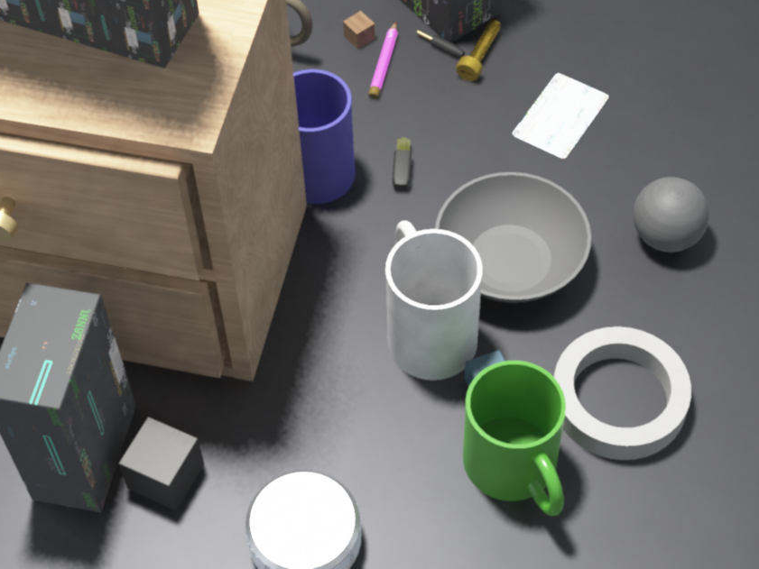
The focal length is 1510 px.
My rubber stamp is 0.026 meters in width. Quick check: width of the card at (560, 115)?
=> 0.053 meters.
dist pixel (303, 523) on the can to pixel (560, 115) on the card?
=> 0.468 meters.
